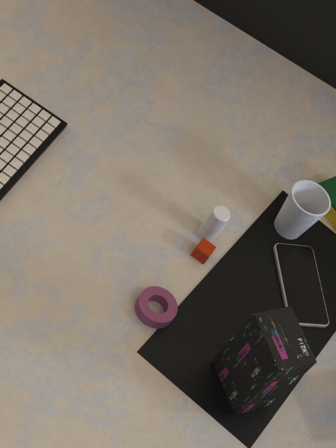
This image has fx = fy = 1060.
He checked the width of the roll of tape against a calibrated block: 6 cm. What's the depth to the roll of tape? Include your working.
True span ≈ 6.0 cm (given)
Endpoints: (139, 295), (172, 319)
Span in pixels = √((172 − 139)² + (319 − 295)²) = 41 px
Depth = focal length × true span / span in pixels = 1060 × 6.0 / 41 = 155.1 cm
